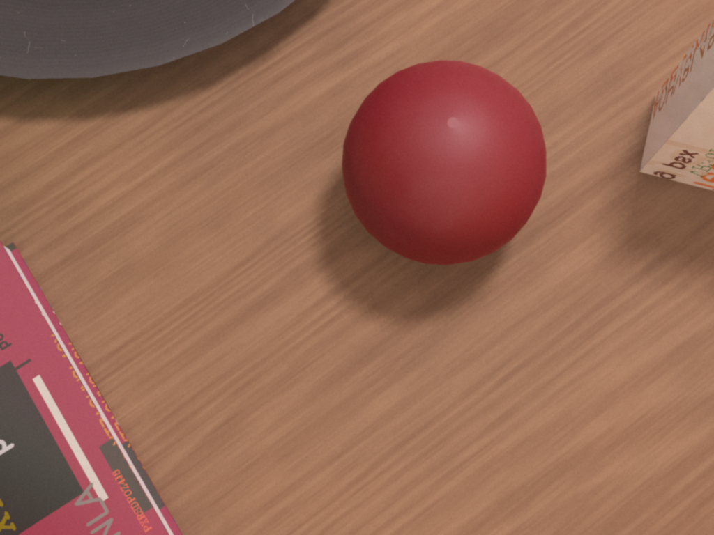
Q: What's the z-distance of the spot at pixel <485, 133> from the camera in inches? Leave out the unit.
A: 8.4
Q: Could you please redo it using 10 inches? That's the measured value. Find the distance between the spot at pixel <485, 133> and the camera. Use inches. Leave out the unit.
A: 10
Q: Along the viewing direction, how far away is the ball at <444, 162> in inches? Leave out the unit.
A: 9.9
